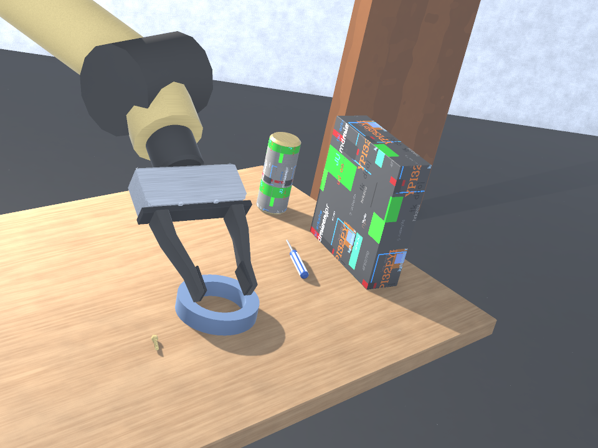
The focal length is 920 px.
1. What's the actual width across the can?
The can: about 5 centimetres.
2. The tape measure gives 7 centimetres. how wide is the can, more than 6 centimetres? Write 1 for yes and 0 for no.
1
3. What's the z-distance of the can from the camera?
204 centimetres.
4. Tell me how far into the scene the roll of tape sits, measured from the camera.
162 centimetres from the camera.
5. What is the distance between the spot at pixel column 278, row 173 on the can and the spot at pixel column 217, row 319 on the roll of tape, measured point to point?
It comes to 52 centimetres.
